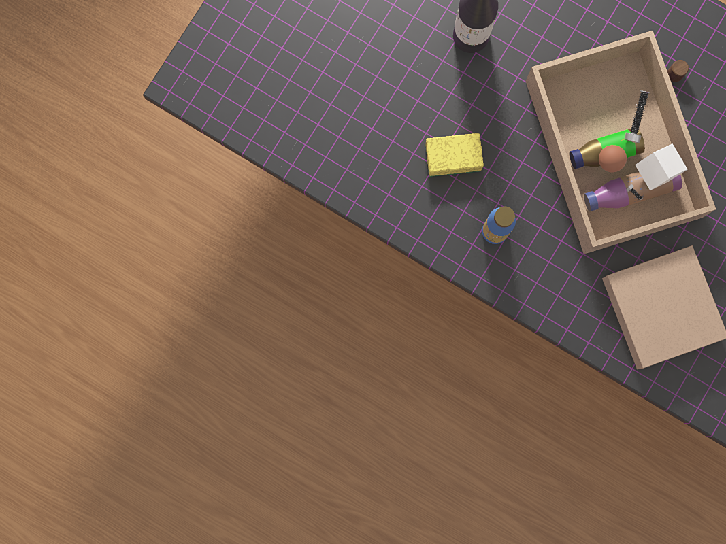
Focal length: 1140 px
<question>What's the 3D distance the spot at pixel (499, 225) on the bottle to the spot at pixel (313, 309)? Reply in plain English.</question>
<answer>Around 0.81 m, point to point.</answer>
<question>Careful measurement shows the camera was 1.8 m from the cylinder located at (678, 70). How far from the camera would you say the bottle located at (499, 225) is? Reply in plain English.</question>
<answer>That's 1.68 m.</answer>
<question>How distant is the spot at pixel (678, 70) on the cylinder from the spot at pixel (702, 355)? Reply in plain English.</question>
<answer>I get 0.45 m.</answer>
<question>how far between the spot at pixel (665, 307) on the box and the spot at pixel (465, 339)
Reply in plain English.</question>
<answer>Straight line: 0.7 m.</answer>
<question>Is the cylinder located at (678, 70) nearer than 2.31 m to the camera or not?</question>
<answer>yes</answer>
